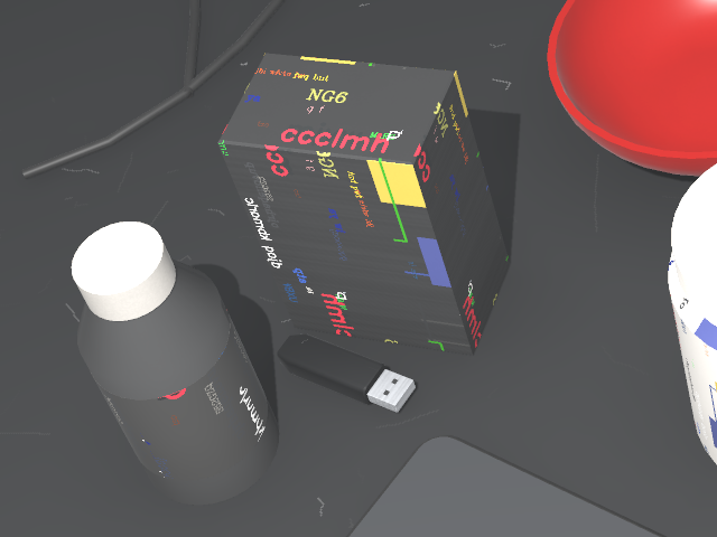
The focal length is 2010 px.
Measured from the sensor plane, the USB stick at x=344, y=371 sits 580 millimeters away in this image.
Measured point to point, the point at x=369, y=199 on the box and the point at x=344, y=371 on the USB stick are 62 millimeters apart.
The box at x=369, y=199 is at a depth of 541 millimeters.
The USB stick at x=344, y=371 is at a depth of 580 millimeters.
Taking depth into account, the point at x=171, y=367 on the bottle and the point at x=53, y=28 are 237 millimeters apart.
